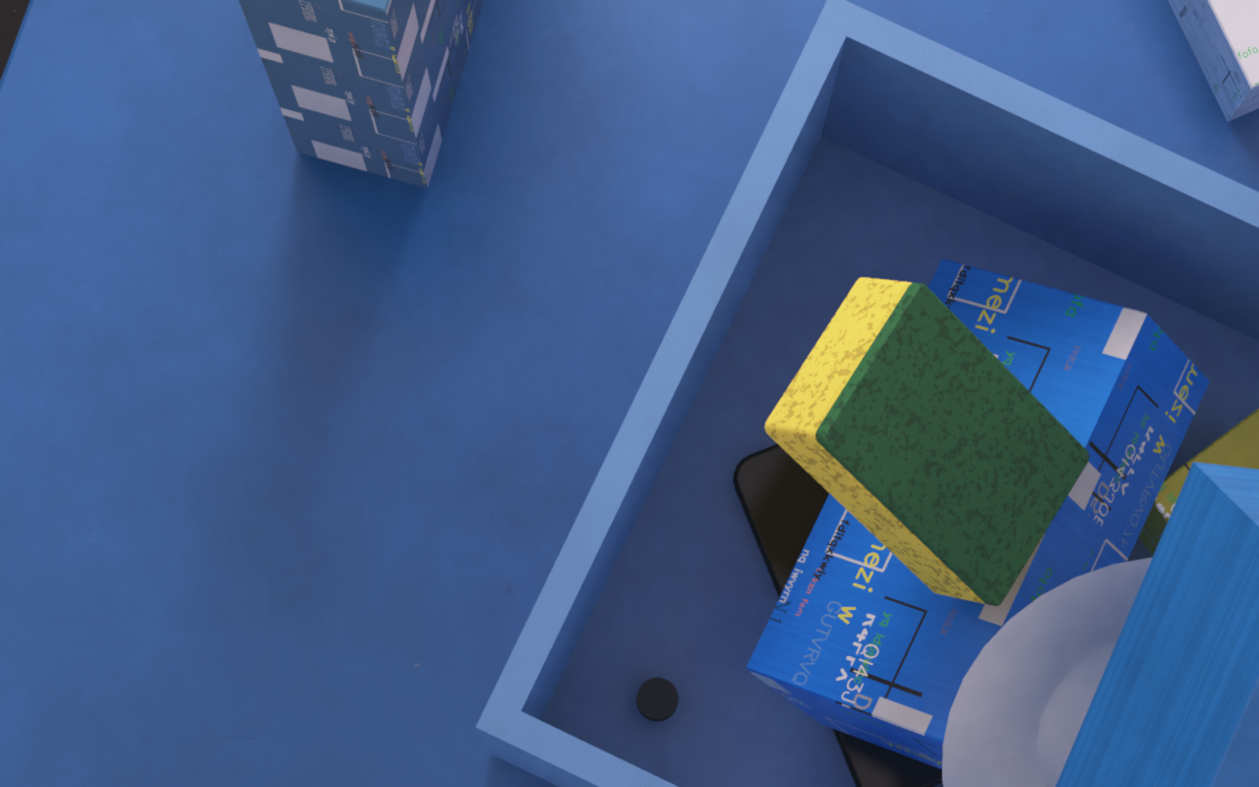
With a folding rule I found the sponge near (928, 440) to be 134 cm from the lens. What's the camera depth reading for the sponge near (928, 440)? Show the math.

Depth: about 134.0 cm (from the question)
There's nothing to calculate: the depth is 134.0 cm.
